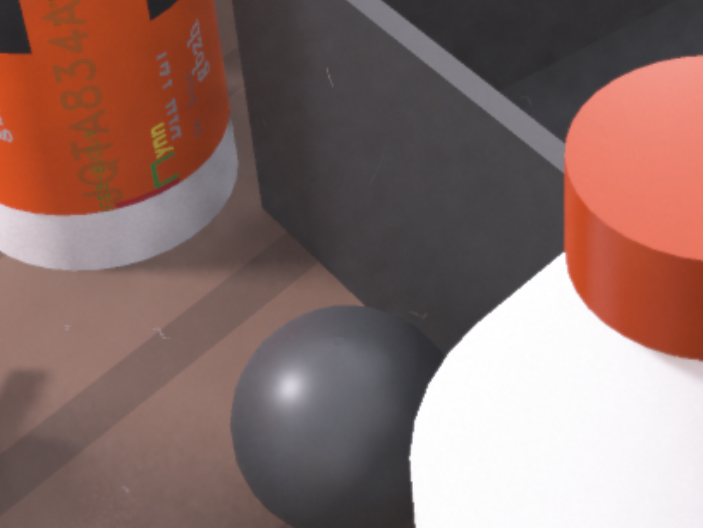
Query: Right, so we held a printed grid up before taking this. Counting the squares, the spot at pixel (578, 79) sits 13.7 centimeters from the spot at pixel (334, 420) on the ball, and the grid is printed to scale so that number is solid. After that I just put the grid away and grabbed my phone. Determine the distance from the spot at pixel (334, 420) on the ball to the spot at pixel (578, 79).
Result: The answer is 13.7 centimeters.
